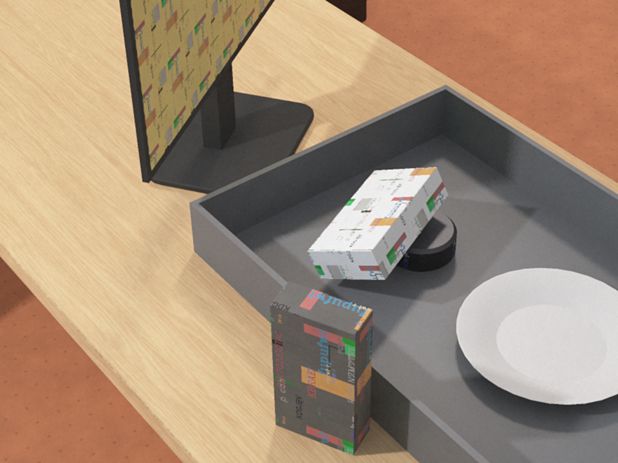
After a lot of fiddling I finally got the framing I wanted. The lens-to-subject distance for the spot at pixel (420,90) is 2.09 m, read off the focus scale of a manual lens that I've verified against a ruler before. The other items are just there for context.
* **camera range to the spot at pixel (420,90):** 2.09 m
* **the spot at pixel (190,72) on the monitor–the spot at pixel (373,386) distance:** 0.53 m
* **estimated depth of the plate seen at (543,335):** 1.62 m
